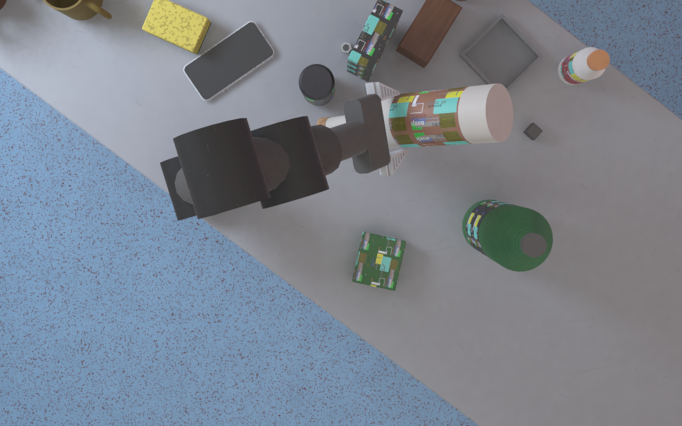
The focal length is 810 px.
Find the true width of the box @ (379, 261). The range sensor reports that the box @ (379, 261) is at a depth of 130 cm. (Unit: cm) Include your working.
Depth = 130.0 cm (as stated)
Endpoints: (357, 256), (400, 265)
Apparent span = sqrt((400 - 357)**2 + (265 - 256)**2) = 44 px
Real span = depth * apparent span / focal length = 130.0 * 44 / 810 = 7.1 cm
